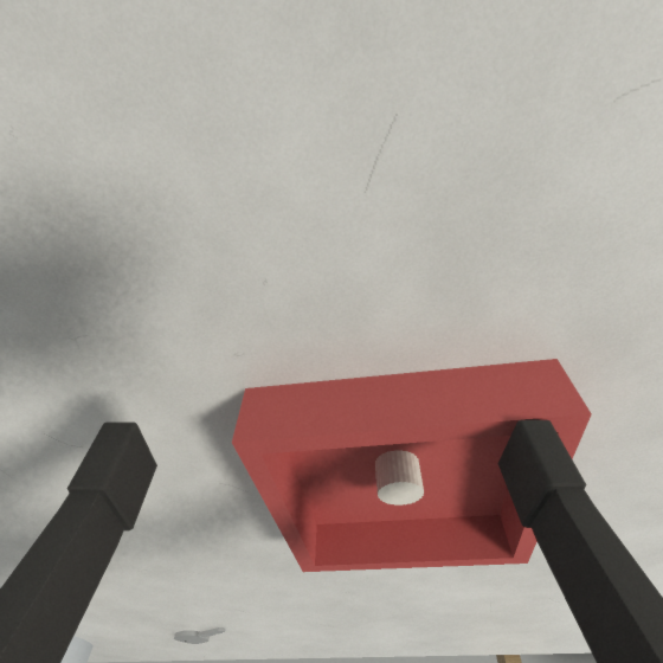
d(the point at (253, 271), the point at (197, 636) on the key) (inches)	14
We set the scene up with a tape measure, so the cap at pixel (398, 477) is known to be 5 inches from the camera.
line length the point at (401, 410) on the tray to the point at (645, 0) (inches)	4
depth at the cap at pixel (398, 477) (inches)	5
